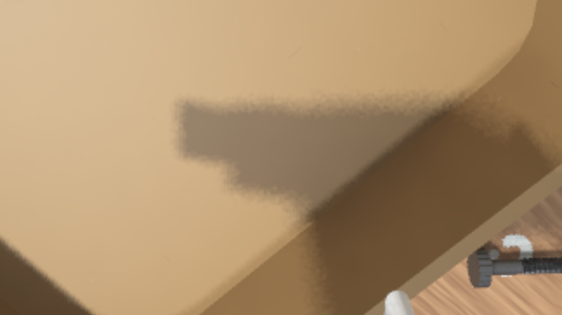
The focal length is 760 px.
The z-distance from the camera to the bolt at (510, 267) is 0.28 m.
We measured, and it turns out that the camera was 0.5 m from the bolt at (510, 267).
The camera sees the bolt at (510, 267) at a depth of 0.5 m.
